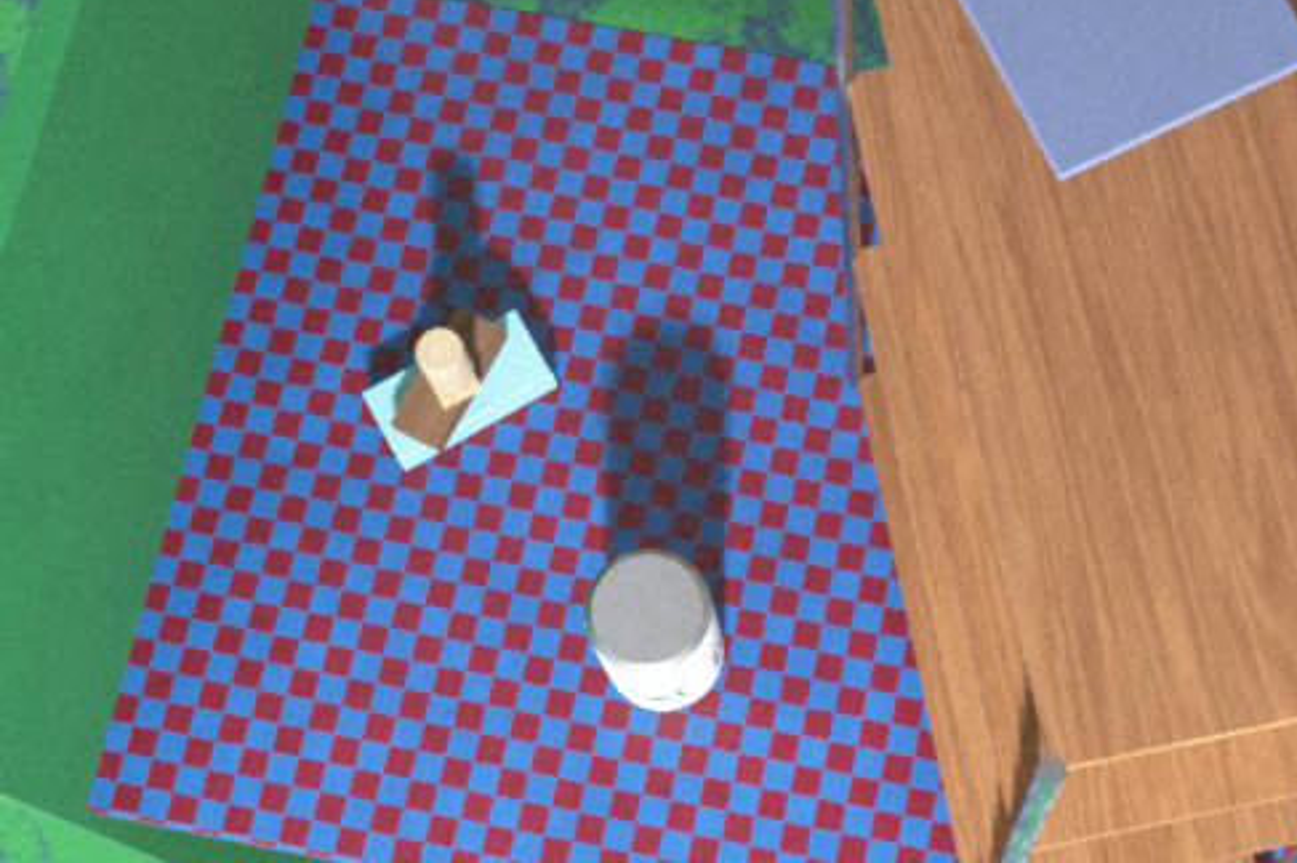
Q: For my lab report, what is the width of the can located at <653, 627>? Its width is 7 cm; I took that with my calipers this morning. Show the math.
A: True size = 7.0 cm (given)
Answer: 7.0 cm
